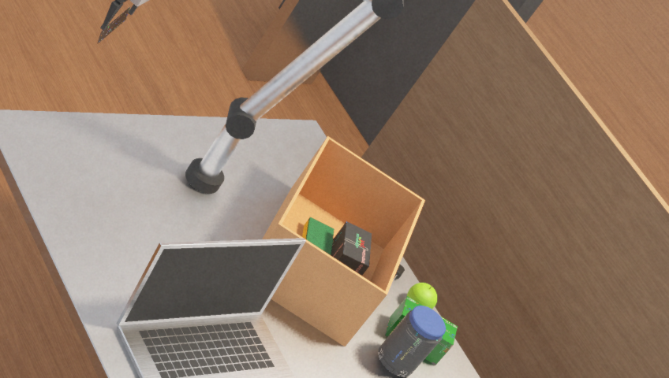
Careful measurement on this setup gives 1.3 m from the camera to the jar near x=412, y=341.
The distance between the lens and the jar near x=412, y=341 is 1.3 m.
